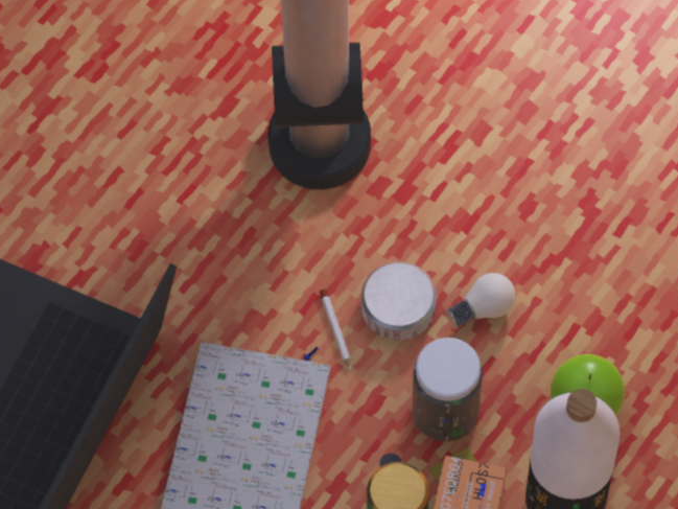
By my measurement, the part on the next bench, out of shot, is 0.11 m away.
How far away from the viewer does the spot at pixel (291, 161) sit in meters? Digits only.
3.29

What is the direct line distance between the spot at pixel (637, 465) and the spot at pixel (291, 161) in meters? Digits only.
0.53

